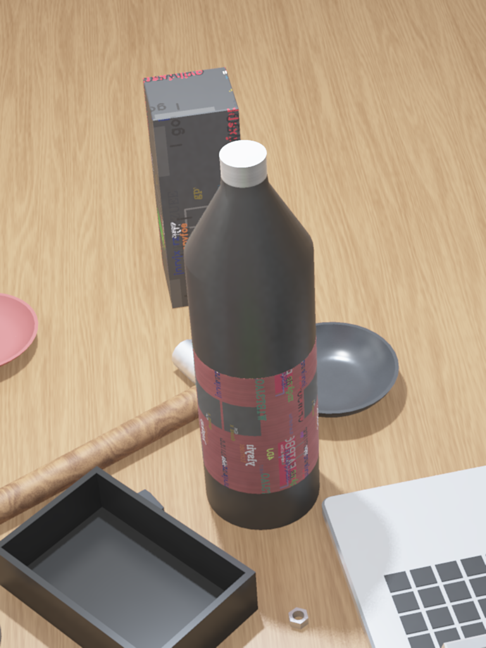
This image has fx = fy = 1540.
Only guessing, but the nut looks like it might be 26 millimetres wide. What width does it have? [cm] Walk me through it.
Distance ≈ 108.6 cm
Opposite edges: (289, 620), (307, 616)
Apparent span = √((307 - 289)² + (620 - 616)²) = 18 px
Physical span = distance × apparent span / focal length = 108.6 × 18 / 1540 = 1.3 cm
